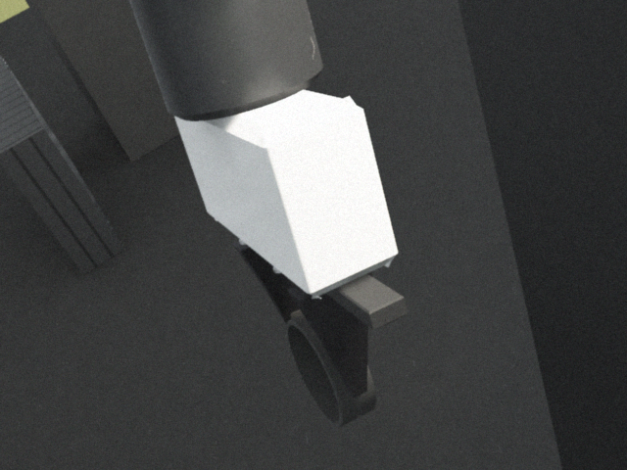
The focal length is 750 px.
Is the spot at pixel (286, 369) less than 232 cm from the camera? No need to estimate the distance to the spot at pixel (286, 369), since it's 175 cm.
yes
